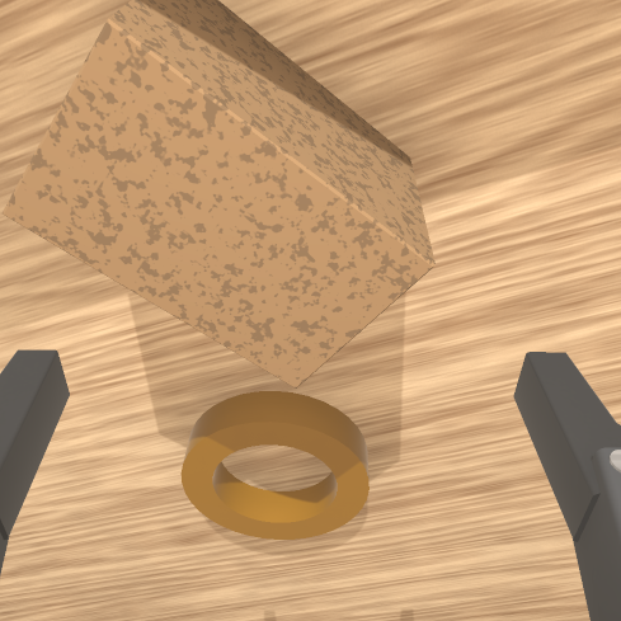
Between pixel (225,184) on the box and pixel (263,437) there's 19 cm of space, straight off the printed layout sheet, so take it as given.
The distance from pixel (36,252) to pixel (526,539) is 36 cm.
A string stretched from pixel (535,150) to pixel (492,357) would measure 11 cm.
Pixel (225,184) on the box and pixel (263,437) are 19 cm apart.
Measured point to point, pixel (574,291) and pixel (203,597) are 37 cm apart.
